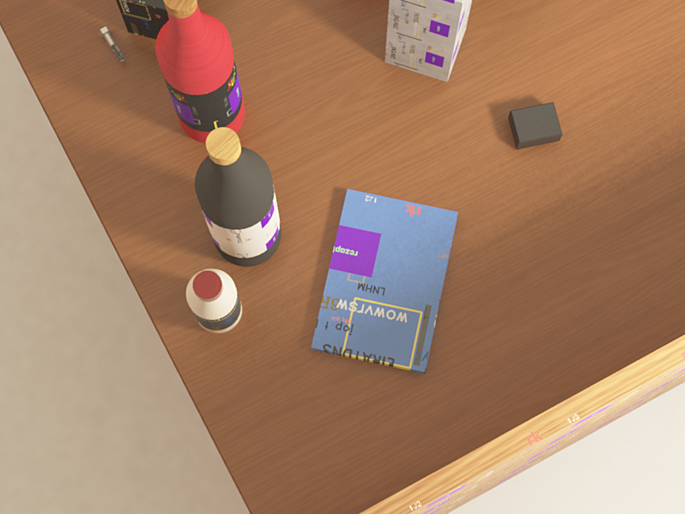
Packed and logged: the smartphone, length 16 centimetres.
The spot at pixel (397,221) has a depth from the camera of 145 centimetres.
